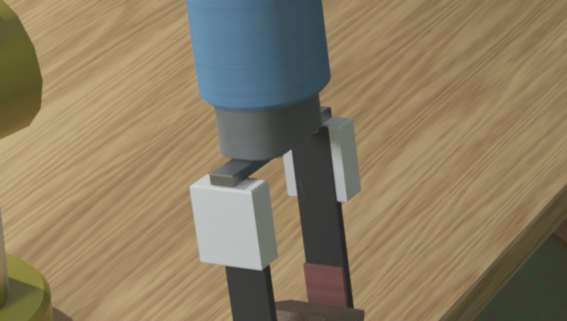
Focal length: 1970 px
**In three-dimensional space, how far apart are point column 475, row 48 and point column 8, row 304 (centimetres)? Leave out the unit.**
53.5

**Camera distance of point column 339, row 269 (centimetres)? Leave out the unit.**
102.8

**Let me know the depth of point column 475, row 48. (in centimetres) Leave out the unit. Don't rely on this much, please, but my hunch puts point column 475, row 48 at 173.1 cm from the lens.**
163

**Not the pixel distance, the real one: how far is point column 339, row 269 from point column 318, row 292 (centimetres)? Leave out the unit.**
2.1

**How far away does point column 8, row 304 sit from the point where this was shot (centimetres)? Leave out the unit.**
125.5

